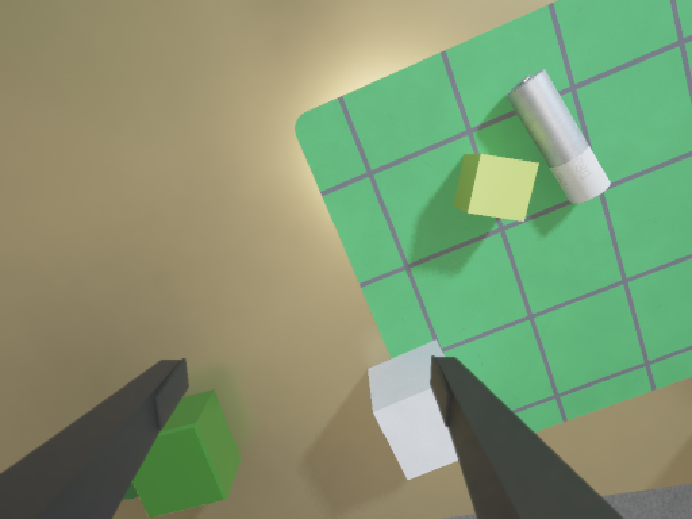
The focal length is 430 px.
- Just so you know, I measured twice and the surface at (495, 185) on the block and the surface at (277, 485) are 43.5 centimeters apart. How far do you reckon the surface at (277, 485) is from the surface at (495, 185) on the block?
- 43.5 centimeters
